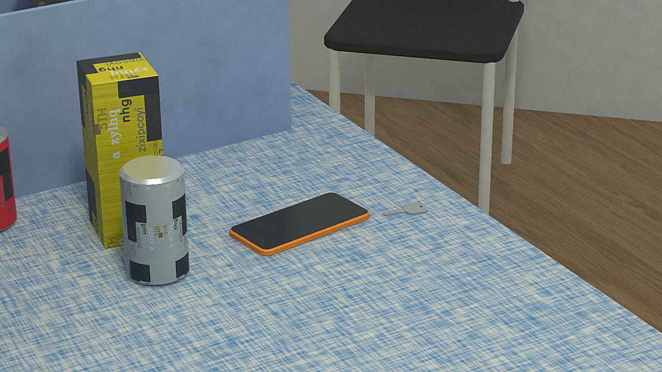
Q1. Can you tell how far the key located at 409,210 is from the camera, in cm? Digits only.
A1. 171

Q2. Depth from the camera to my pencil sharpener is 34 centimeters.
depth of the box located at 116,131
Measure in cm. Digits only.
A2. 159

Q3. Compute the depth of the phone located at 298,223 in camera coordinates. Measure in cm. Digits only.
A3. 167

